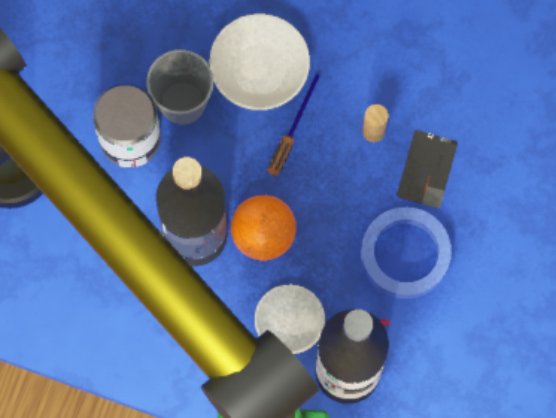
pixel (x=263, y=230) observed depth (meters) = 2.62
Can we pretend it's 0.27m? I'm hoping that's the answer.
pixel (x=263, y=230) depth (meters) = 2.62
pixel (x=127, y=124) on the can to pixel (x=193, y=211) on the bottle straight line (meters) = 0.19
